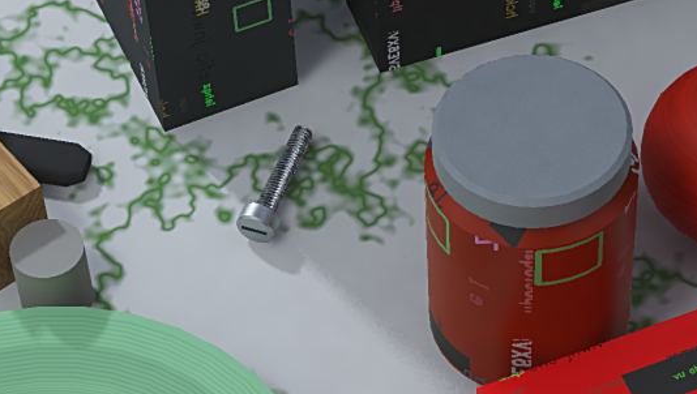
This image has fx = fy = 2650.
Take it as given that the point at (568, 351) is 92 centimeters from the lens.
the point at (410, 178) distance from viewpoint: 101 centimeters
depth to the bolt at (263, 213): 98.4 centimeters
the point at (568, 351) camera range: 92 centimeters
